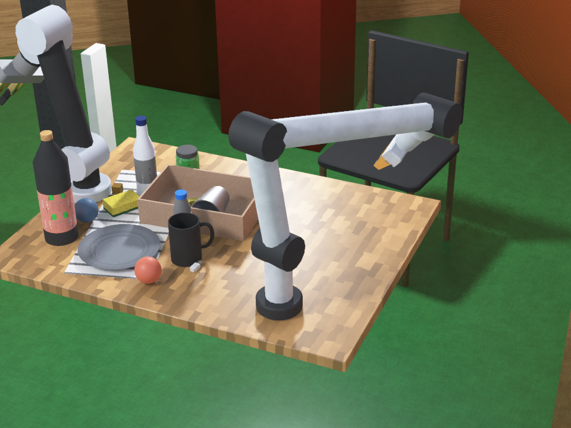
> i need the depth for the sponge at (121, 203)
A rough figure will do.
2.9 meters
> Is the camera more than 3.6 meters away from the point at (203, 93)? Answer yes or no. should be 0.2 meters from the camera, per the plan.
Yes
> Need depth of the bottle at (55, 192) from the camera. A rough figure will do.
2.7 meters
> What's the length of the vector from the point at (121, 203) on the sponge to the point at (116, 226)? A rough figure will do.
0.1 meters
